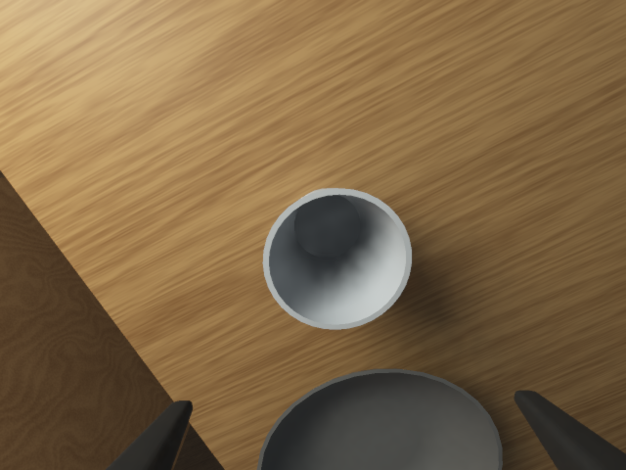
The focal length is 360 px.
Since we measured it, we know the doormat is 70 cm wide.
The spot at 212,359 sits 28.5 cm from the camera.
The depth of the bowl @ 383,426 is 30.2 cm.
